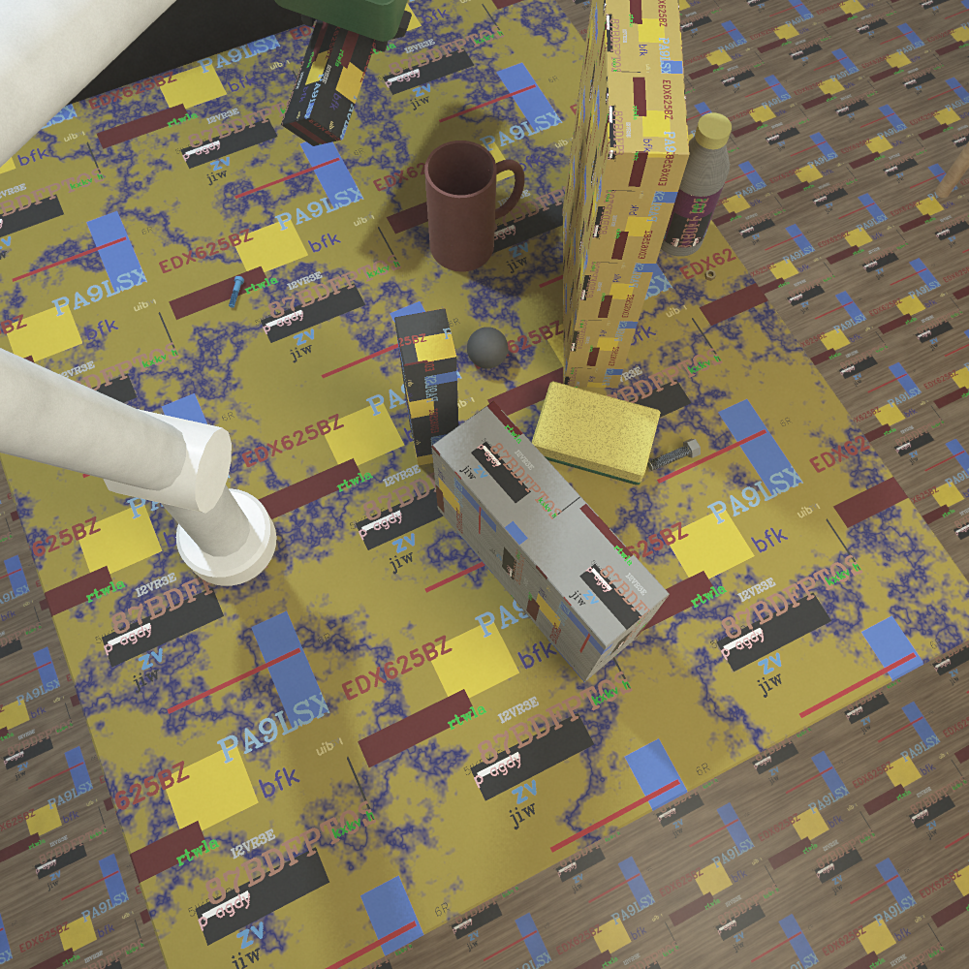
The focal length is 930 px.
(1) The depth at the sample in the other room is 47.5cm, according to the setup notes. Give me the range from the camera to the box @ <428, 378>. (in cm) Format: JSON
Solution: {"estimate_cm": 72.1}
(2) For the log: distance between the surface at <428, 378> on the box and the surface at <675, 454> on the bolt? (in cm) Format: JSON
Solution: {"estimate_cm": 27.1}
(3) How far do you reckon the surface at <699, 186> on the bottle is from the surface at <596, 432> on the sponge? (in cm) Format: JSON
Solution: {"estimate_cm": 25}
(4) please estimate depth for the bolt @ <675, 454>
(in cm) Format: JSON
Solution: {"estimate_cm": 86.6}
